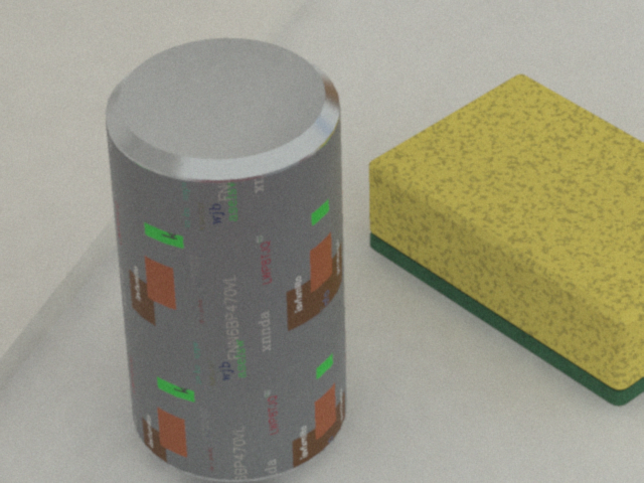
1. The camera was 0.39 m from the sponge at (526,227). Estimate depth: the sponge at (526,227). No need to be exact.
0.39 m.
